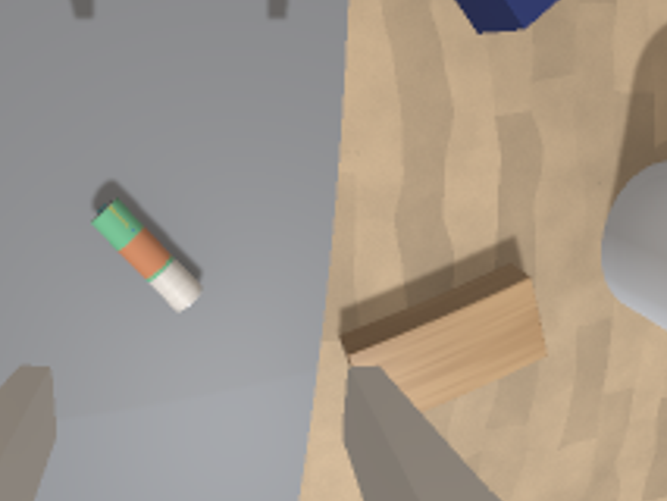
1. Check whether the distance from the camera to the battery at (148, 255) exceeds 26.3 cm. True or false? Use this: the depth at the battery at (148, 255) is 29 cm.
true
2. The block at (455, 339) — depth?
Depth: 32.1 cm.
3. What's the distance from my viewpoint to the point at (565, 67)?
32.1 cm.
